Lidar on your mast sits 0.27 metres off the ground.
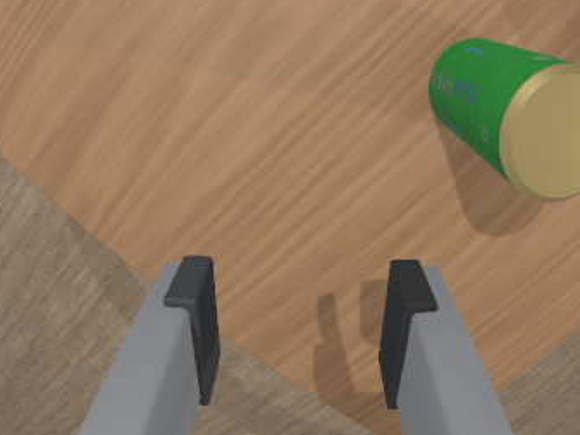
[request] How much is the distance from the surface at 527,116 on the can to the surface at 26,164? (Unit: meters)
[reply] 0.326 metres
